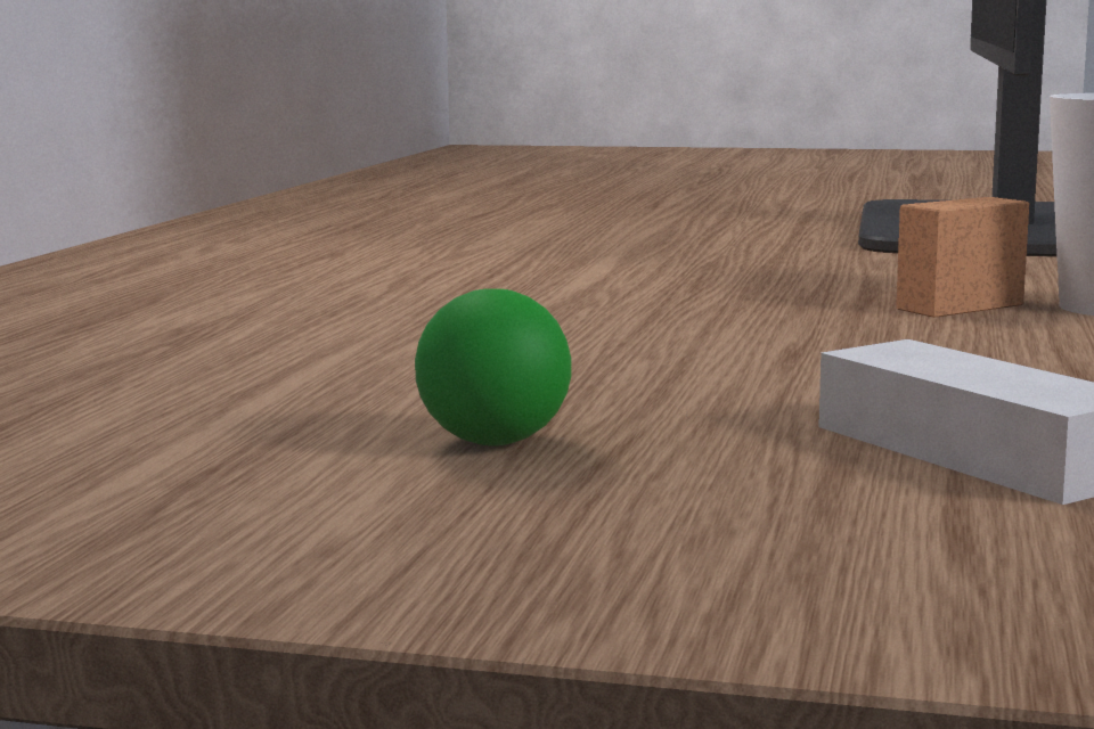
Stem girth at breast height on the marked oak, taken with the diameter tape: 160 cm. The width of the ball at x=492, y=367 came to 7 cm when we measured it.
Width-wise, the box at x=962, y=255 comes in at 9 cm.
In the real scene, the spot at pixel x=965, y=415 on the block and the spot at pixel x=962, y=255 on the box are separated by 37 cm, point to point.
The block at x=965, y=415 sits 67 cm from the camera.
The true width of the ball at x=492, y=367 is 7 cm.
